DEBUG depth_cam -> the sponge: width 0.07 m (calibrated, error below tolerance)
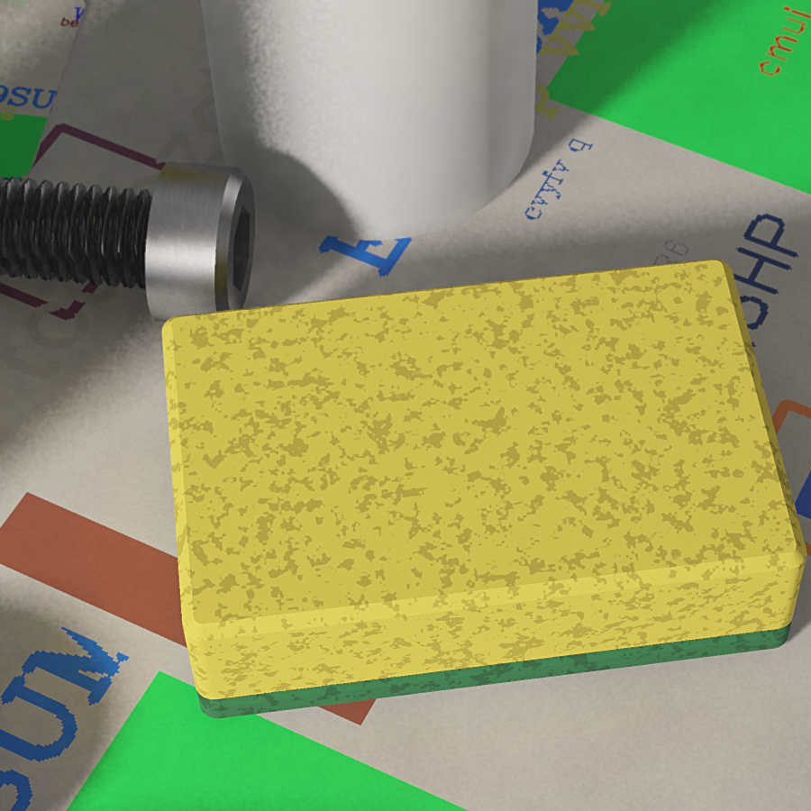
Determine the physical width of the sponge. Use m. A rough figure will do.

The stated value is 0.07 m.

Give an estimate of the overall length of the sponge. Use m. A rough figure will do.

0.1 m end to end.

